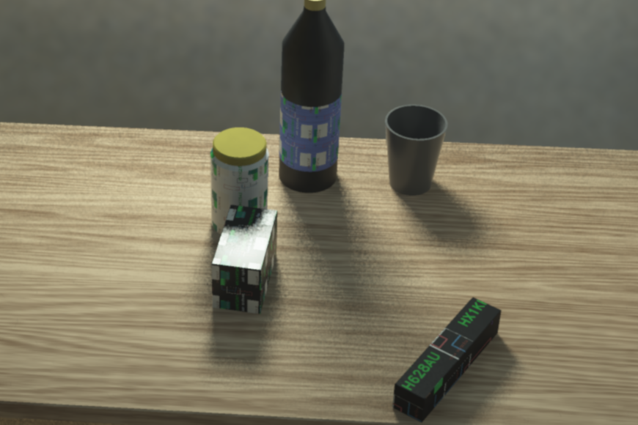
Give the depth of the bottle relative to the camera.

Approximately 188 centimetres.

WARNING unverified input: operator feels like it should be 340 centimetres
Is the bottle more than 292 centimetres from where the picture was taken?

No.

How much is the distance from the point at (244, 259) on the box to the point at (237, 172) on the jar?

Approximately 14 centimetres.

